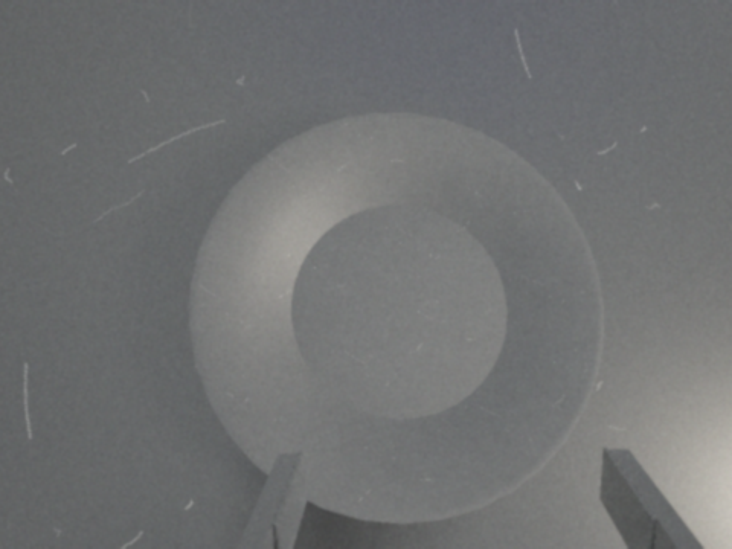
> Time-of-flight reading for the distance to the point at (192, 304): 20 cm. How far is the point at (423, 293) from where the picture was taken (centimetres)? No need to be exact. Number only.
22
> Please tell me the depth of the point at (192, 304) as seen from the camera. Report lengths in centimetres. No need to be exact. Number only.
20
